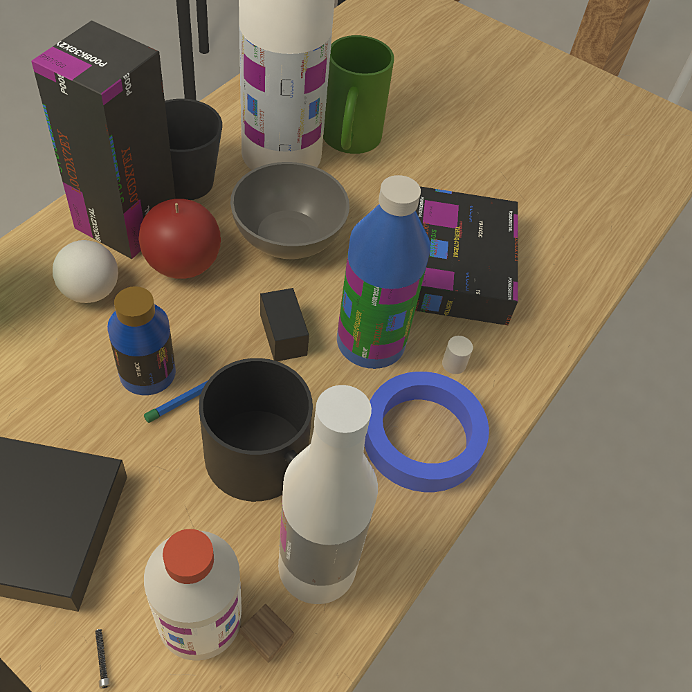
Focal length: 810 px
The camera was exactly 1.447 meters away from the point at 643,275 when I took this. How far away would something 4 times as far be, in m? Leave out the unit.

5.788

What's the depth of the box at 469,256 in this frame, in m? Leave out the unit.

0.579

